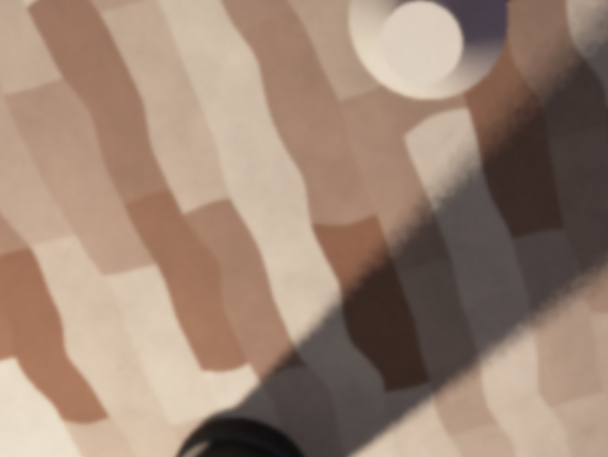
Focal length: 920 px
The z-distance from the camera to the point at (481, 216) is 519 millimetres.
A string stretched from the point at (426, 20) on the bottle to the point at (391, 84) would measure 56 millimetres.
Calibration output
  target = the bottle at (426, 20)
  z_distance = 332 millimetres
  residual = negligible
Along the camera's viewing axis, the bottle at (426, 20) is 332 millimetres out.
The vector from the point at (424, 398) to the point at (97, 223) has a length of 223 millimetres.
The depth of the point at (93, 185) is 554 millimetres.
